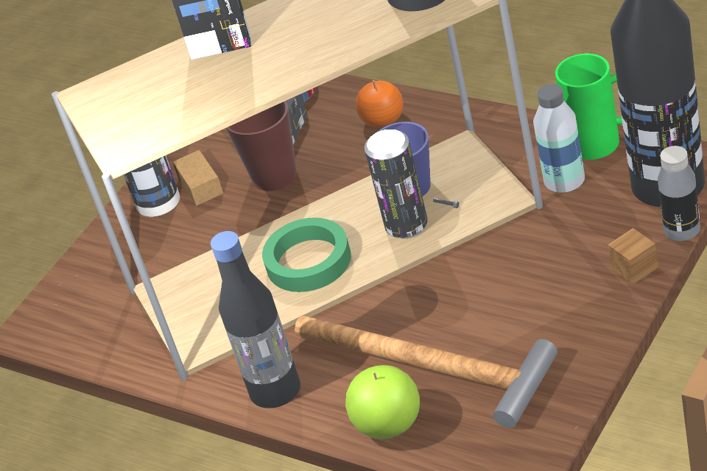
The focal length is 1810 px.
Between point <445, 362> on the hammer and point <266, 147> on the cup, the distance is 0.42 m.
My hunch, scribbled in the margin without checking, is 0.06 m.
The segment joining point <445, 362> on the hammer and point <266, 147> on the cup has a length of 0.42 m.
